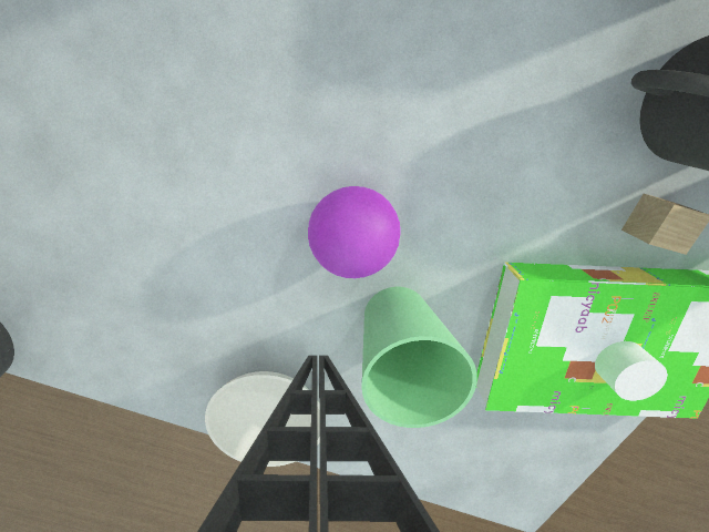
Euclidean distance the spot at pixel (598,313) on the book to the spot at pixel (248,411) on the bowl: 31.7 cm.
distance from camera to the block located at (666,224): 33.2 cm.
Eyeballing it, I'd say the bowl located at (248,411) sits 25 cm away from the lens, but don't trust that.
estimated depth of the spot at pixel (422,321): 30.2 cm.
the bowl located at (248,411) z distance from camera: 40.8 cm.
